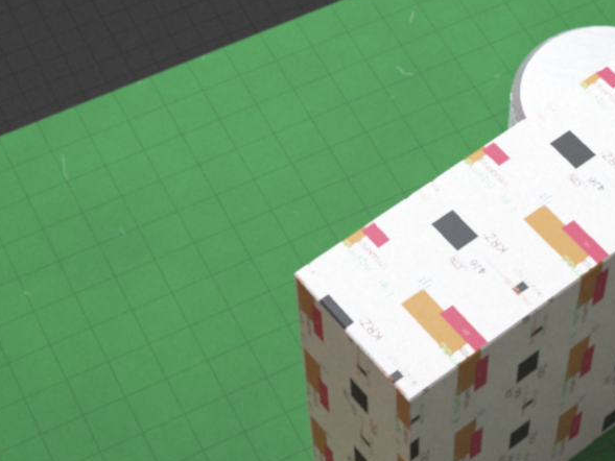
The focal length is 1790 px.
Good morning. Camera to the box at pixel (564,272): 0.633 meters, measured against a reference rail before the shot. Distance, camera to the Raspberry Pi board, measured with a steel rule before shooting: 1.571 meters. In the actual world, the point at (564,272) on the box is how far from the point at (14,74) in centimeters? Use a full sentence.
Measured in 3D, the distance from the point at (564,272) on the box to the point at (14,74) is 150.8 cm.

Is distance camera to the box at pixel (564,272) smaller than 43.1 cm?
no

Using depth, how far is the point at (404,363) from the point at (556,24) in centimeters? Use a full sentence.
Measured in 3D, the distance from the point at (404,363) to the point at (556,24) is 34 cm.

